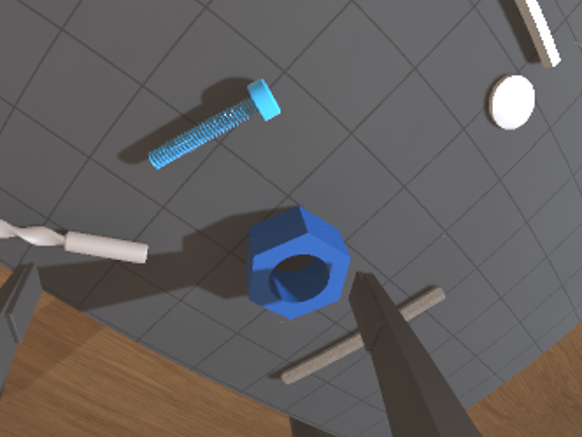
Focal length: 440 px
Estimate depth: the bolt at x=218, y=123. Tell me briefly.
In camera coordinates, the bolt at x=218, y=123 has a depth of 12.3 cm.

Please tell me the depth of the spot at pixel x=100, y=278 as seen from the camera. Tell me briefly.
Seen from the camera, the spot at pixel x=100, y=278 lies at a depth of 15.3 cm.

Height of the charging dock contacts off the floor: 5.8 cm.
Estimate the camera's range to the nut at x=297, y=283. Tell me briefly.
The nut at x=297, y=283 is at a depth of 16 cm.

